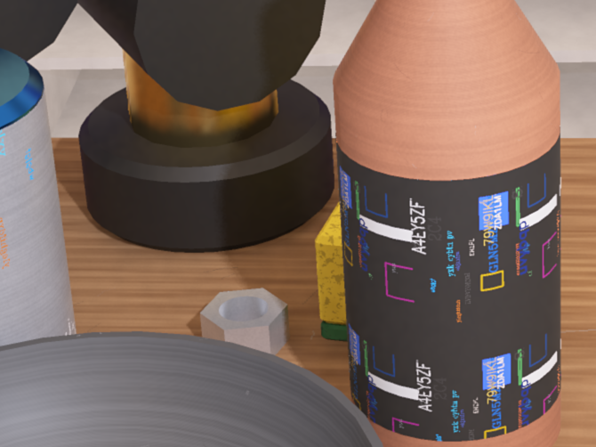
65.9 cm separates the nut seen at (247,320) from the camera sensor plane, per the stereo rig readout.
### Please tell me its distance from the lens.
65.9 cm.

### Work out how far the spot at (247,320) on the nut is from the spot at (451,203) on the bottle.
13.3 cm.

